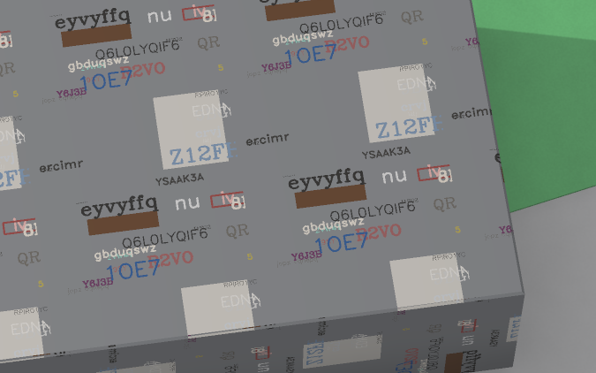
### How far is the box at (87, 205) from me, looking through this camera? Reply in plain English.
The camera is 4.2 feet from the box at (87, 205).

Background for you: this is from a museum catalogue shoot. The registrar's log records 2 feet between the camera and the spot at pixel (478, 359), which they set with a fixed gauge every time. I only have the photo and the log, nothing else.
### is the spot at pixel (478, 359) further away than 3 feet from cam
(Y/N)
N.

